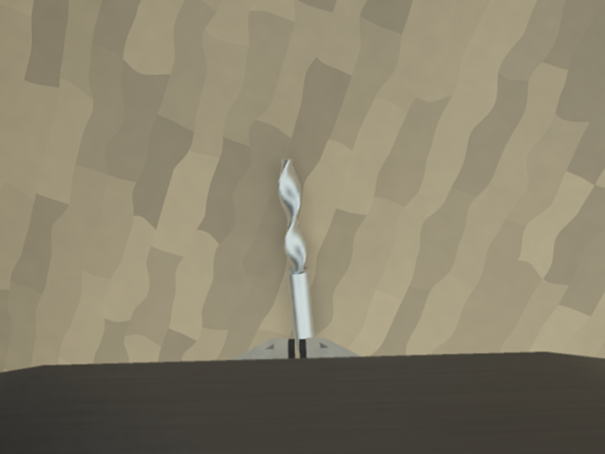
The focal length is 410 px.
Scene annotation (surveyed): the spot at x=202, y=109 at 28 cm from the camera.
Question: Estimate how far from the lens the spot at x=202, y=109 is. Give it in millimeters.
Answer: No need to estimate: it's 280 millimeters.

